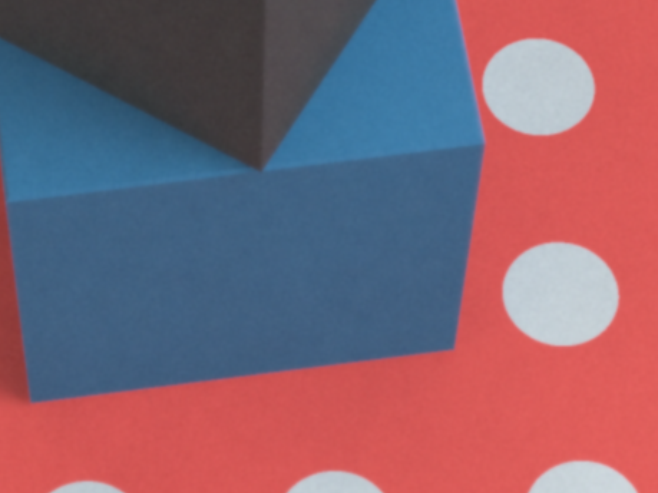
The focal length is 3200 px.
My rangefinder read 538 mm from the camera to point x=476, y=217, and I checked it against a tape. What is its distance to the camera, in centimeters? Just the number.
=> 53.8
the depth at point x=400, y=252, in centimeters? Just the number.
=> 49.2
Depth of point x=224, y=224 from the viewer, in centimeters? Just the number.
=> 47.4
